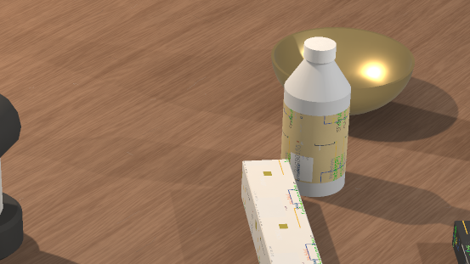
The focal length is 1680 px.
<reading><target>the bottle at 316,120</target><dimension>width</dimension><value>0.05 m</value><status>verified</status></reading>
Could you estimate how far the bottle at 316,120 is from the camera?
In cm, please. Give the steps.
Physical size = 5.0 cm (given)
Edge pixels: (283, 115), (349, 118)
Apparent size = √((349 − 283)² + (118 − 115)²) = 66 px
Depth = focal length × physical size / apparent size = 1680 × 5.0 / 66 = 127.3 cm
